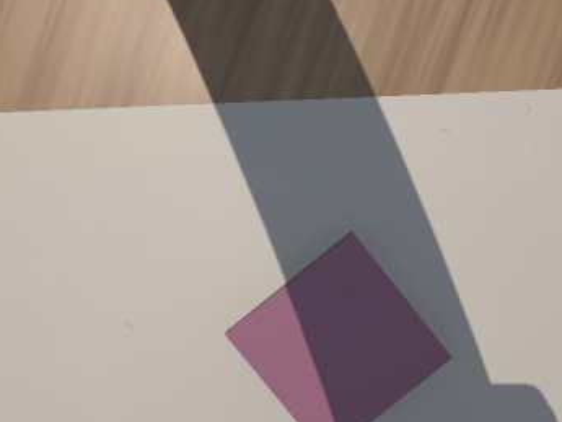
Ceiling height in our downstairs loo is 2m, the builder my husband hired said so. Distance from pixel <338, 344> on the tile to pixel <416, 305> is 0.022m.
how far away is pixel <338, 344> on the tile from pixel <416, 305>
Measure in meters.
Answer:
0.022m.
